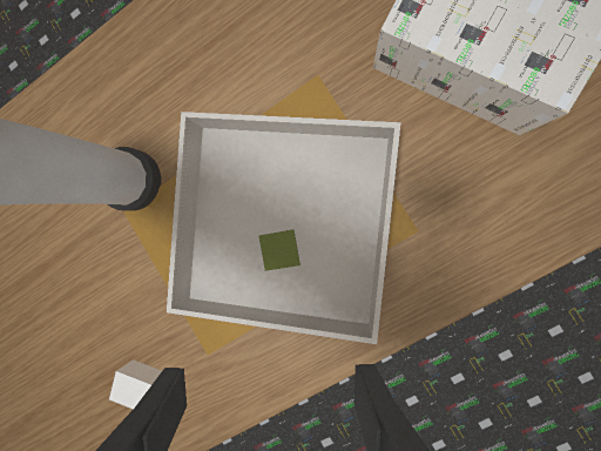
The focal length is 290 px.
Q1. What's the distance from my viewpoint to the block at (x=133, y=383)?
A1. 40.5 centimetres.

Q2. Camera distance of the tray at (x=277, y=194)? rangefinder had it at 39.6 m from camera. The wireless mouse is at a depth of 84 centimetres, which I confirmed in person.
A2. 39.6 m can't be right. It looks like about 39.6 centimetres.

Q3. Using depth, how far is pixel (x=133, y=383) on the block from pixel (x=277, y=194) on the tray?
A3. 32.9 centimetres.

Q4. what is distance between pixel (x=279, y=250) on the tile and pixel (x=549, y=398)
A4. 143 centimetres.

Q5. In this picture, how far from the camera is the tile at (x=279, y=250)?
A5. 39.5 centimetres.

